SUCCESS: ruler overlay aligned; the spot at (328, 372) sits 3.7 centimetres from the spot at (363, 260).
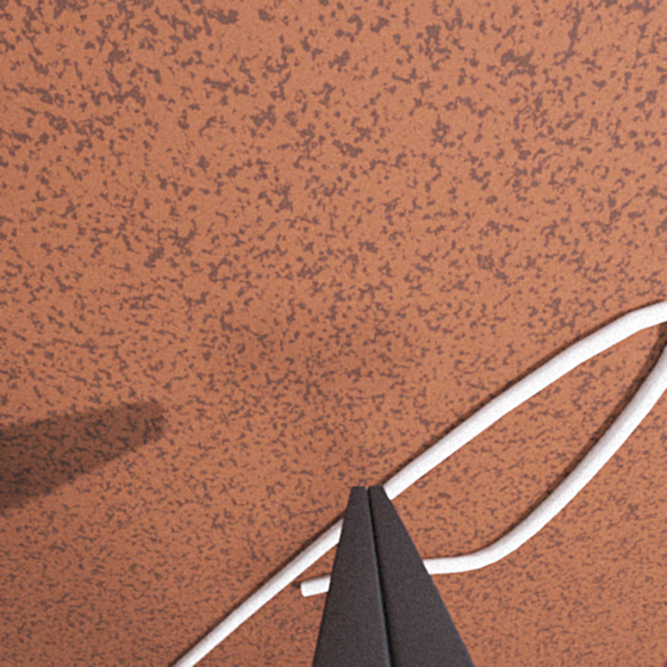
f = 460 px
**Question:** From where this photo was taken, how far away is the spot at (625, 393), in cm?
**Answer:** 15 centimetres

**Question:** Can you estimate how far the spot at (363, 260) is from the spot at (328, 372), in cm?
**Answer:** 3.7 centimetres

